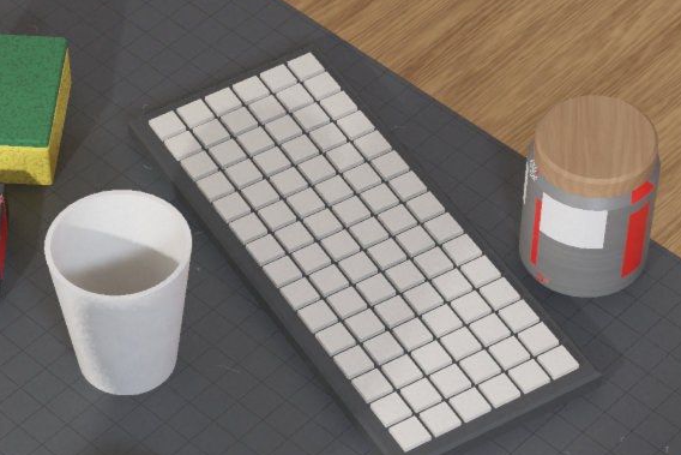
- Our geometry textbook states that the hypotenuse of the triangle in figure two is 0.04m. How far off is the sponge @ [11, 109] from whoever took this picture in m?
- 1.49m
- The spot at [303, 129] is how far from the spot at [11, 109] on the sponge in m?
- 0.17m
